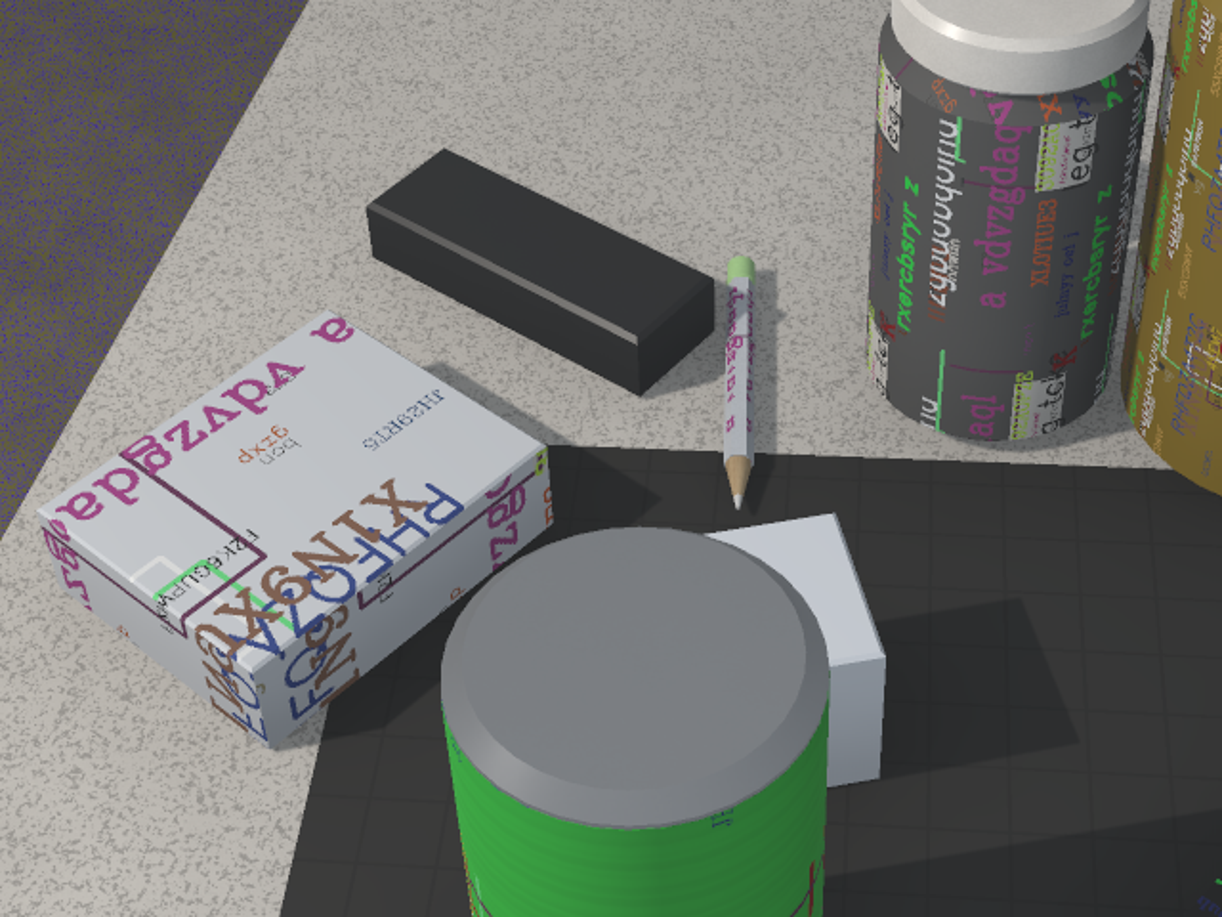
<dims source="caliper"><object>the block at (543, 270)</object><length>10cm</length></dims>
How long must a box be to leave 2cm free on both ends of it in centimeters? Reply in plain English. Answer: Going by the figure you gave, it's 14cm.
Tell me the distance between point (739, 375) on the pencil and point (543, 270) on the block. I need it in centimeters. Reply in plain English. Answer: 6cm
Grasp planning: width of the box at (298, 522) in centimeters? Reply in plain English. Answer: 10cm wide.
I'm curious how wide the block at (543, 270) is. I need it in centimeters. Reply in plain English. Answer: 4cm
